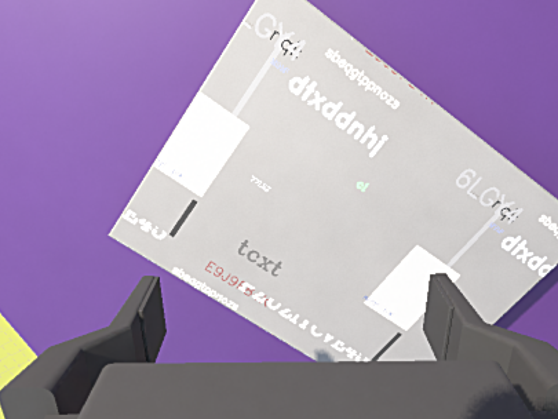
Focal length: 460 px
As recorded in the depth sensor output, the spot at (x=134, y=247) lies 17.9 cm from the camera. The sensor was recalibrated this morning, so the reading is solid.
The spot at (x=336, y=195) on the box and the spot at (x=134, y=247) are 8.1 cm apart.
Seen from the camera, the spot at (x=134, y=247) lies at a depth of 17.9 cm.
